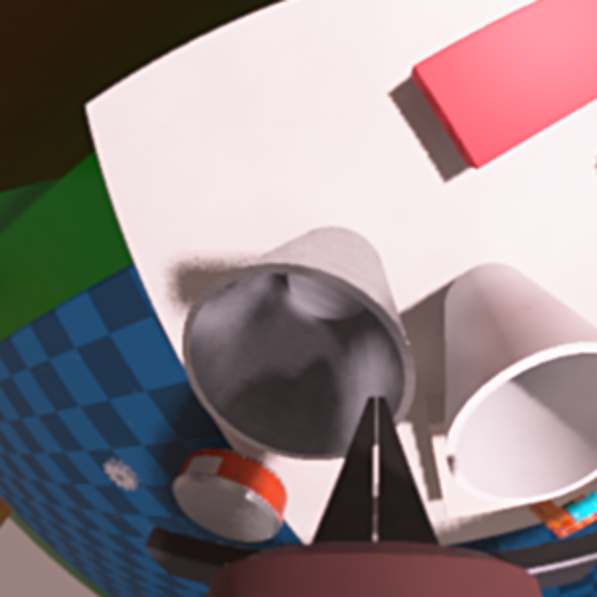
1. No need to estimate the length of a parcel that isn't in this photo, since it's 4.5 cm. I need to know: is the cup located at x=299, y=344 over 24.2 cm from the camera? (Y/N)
N
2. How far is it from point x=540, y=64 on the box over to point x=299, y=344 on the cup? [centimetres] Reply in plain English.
The distance is about 16.4 cm.
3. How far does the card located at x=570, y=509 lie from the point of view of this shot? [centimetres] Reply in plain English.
Close to 23.8 cm.
